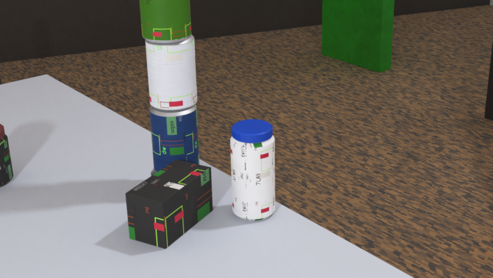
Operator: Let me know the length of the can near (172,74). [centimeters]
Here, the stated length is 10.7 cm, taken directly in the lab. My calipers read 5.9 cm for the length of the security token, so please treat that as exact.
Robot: 10.7
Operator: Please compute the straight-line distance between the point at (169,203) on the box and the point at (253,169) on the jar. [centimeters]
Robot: 13.3
